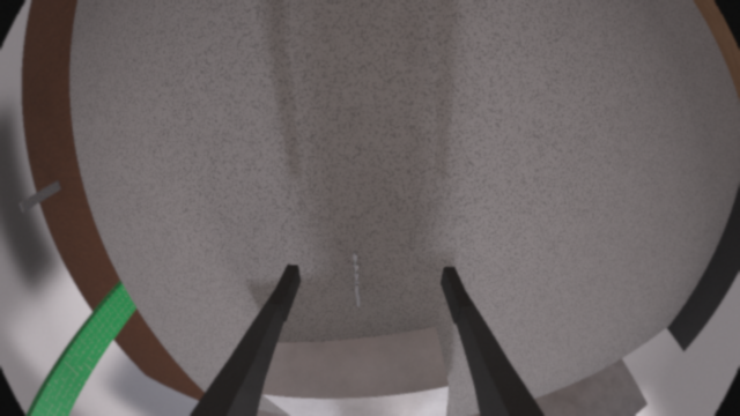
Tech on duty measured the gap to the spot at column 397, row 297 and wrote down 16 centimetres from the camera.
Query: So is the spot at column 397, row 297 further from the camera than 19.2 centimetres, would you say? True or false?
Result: False.
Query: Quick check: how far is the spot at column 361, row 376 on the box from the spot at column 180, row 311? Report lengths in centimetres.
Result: The vector from the spot at column 361, row 376 on the box to the spot at column 180, row 311 has a length of 18.1 centimetres.
